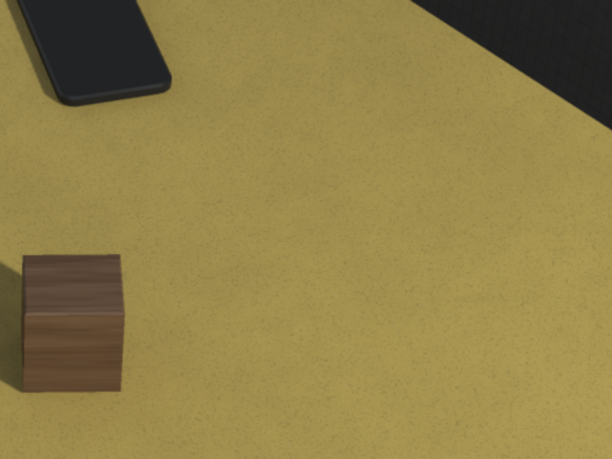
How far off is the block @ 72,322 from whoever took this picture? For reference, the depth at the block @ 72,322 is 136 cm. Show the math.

Depth ~ 136.0 cm, as given
Answer: 136.0 cm
